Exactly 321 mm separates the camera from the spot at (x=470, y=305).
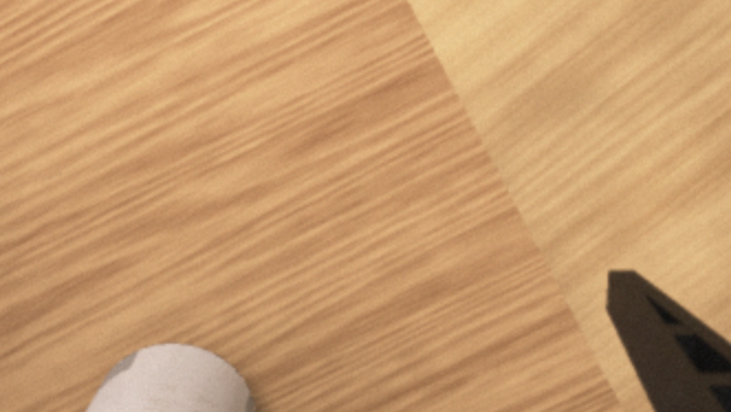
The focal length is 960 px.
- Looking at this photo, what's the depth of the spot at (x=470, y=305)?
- 321 mm.
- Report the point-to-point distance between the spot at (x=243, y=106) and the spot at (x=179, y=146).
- 24 mm.
